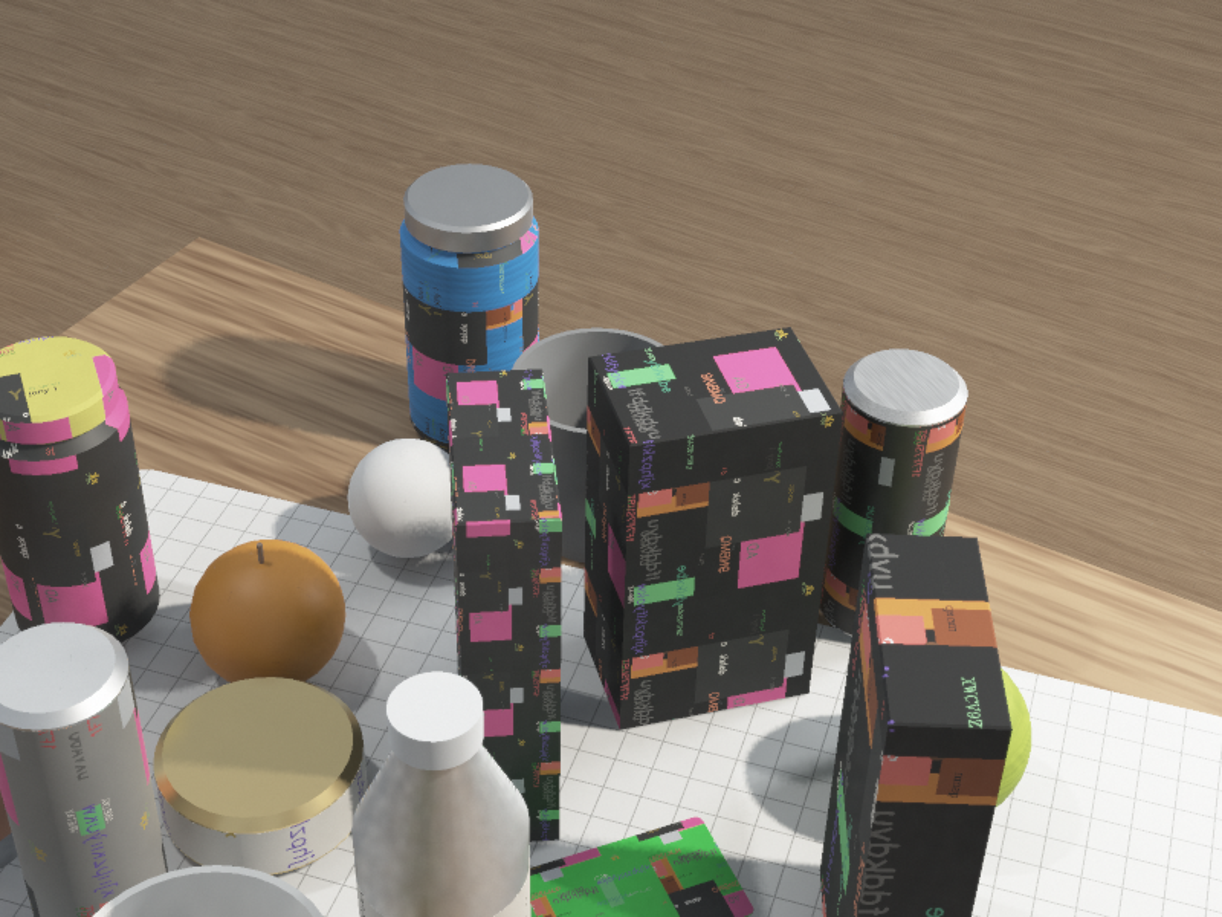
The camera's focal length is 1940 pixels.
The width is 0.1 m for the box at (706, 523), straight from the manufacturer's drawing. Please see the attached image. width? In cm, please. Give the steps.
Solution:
Real size = 10.0 cm (as stated)
There's nothing to calculate: the width is 10.0 cm.
